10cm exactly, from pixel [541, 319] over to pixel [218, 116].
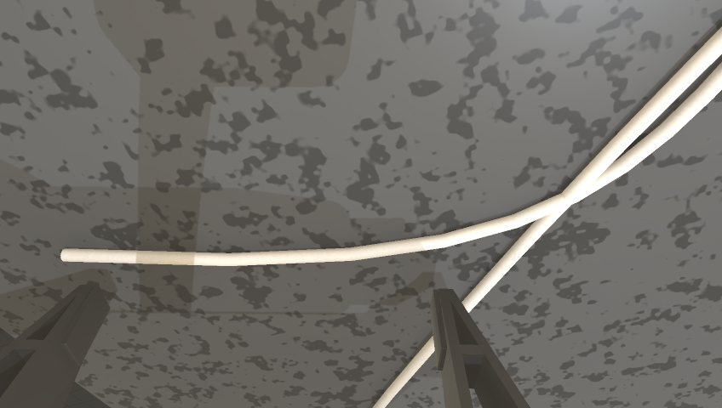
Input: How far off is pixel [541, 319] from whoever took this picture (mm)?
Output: 132
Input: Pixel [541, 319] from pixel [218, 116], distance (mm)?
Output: 100
